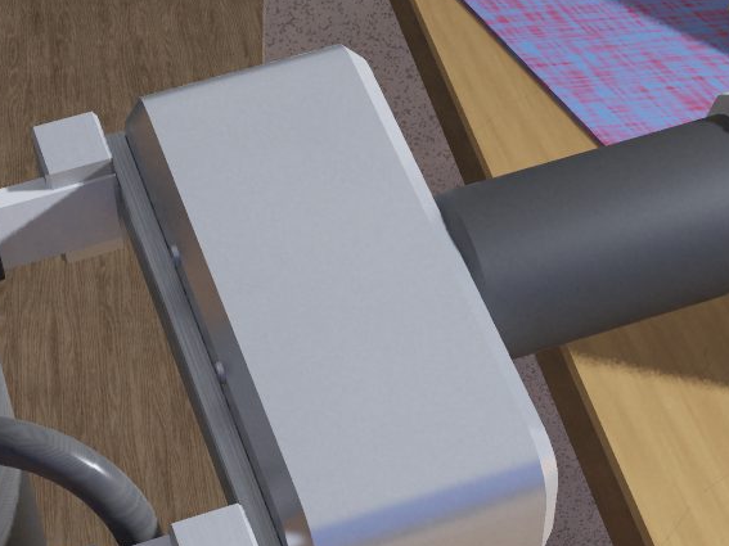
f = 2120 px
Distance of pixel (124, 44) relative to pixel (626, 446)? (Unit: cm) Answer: 279.1 cm
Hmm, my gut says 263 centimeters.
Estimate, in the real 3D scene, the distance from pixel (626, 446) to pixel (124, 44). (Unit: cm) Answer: 279.1 cm
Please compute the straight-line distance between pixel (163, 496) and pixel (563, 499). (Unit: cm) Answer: 55.9 cm
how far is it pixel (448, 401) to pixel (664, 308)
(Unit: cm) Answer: 7.3 cm
